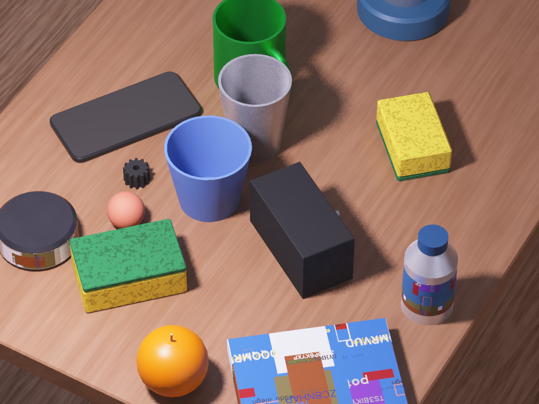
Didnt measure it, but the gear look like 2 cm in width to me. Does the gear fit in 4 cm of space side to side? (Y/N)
Y
